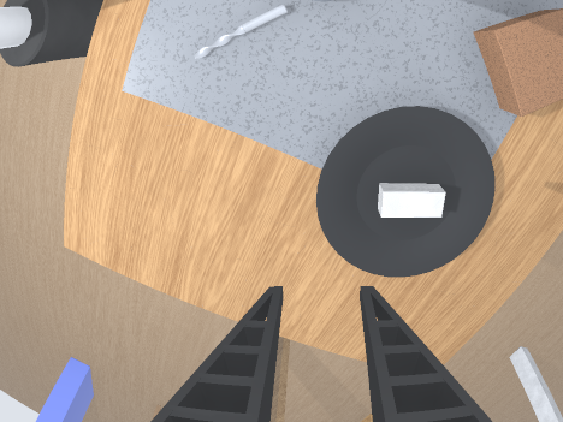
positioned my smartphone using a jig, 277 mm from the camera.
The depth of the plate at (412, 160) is 291 mm.
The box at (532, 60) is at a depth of 201 mm.
